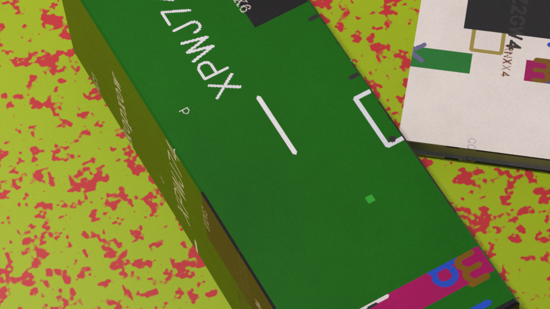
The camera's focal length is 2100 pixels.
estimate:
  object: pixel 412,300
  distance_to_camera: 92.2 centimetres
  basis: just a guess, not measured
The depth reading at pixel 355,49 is 79.3 centimetres.
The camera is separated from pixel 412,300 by 66.7 centimetres.
